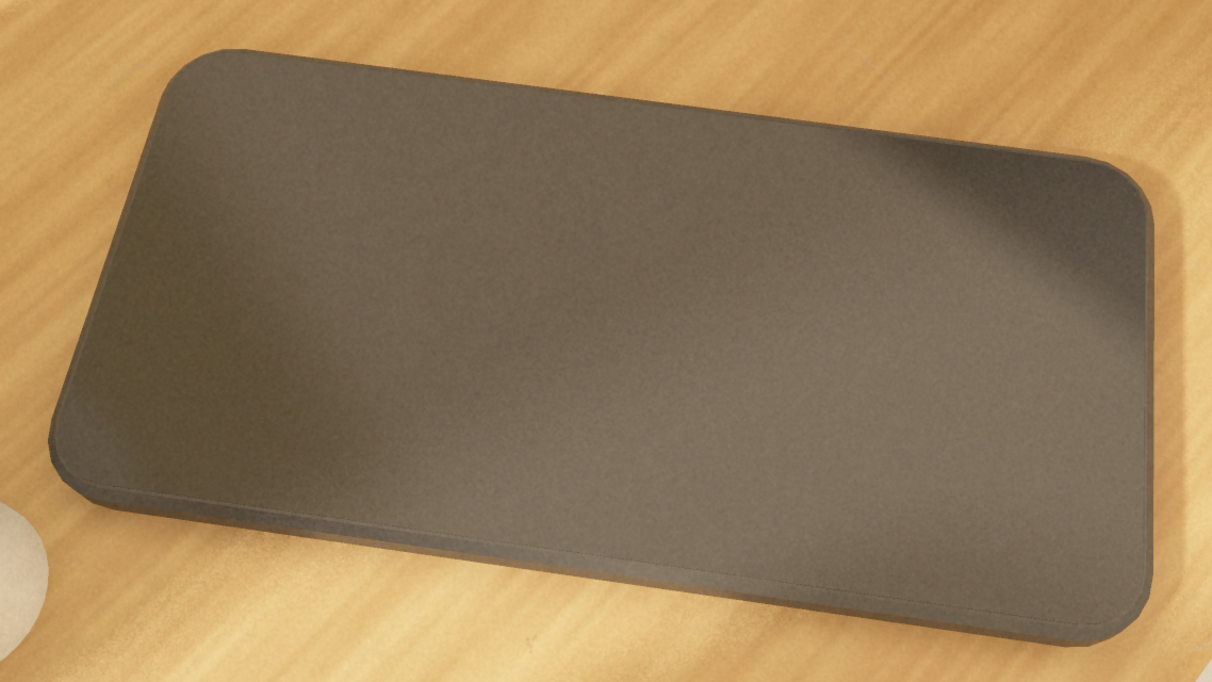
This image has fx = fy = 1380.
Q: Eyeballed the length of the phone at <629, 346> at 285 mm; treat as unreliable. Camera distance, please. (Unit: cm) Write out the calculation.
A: Physical size ≈ 16.0 cm
Edge pixels: (104, 263), (1152, 412)
Size in pixels = √((1152 − 104)² + (412 − 263)²) = 1059 px
Depth = focal length × physical size ÷ size in pixels = 1380 × 16.0 ÷ 1059 = 20.8 cm
